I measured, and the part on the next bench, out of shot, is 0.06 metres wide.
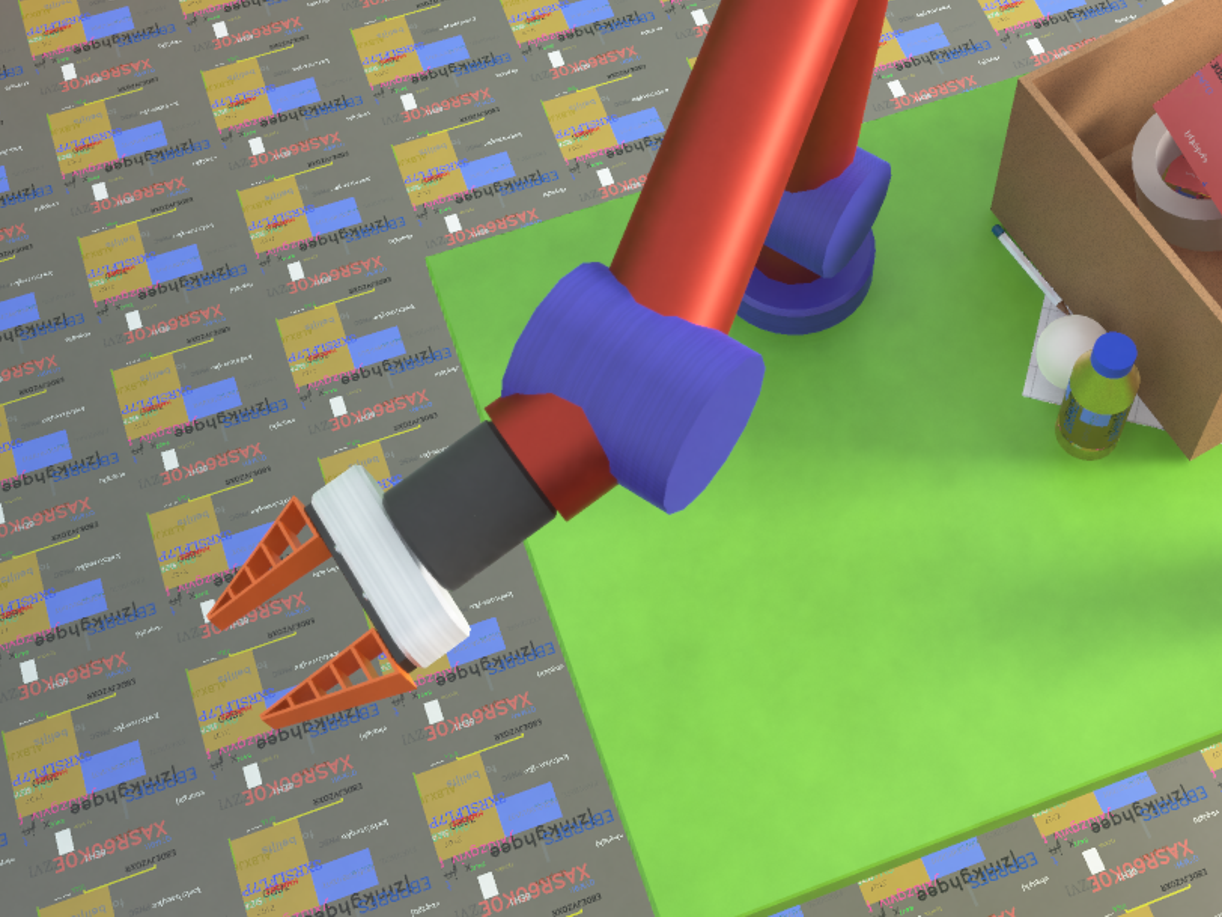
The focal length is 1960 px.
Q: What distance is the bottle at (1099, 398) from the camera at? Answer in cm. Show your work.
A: Real size ≈ 4.6 cm
Edges: (1067, 385), (1130, 406)
Apparent size = √((1130 - 1067)² + (406 - 385)²) = 66 px
Depth = focal length · real size / apparent size = 1960 · 4.6 / 66 = 136.6 cm
